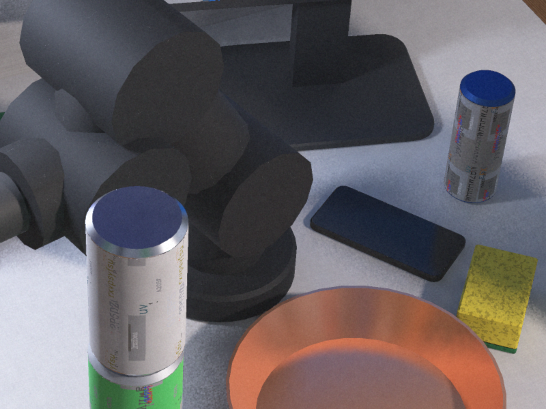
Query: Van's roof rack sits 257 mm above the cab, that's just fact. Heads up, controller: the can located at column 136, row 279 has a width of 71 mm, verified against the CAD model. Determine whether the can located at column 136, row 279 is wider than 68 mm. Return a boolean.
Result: True
